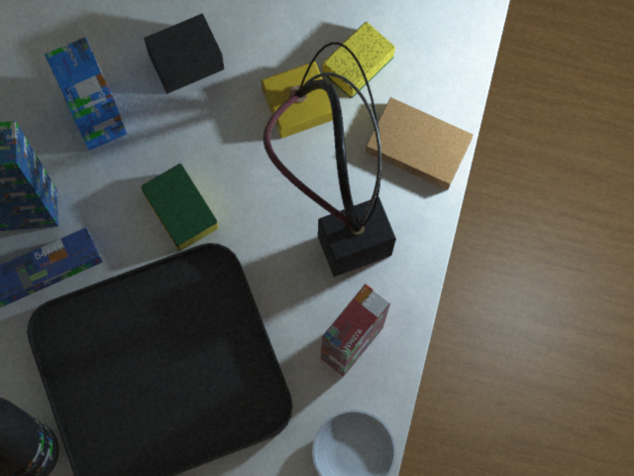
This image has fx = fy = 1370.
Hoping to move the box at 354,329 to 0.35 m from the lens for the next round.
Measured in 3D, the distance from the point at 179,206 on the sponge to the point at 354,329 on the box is 0.34 m.
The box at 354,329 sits 1.76 m from the camera.
